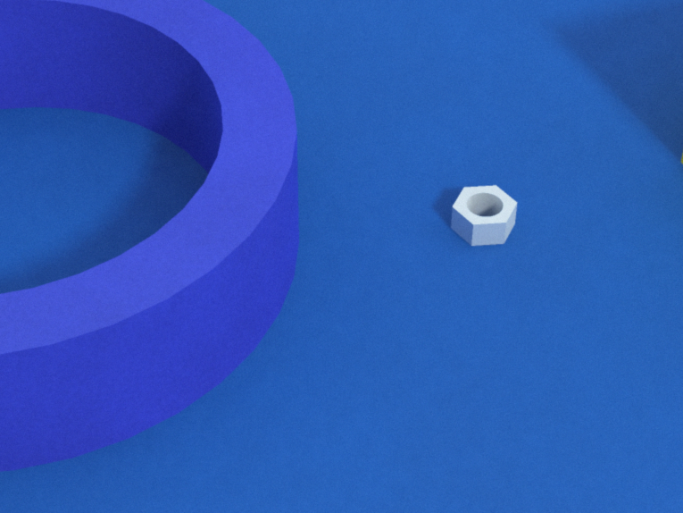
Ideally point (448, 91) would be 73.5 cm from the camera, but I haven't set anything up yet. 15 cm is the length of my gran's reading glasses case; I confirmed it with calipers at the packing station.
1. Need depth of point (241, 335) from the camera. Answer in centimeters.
~22.9 cm
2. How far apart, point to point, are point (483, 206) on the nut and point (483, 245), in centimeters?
~0.8 cm
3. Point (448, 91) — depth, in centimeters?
~28.5 cm
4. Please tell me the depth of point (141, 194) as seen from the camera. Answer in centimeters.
~26.2 cm
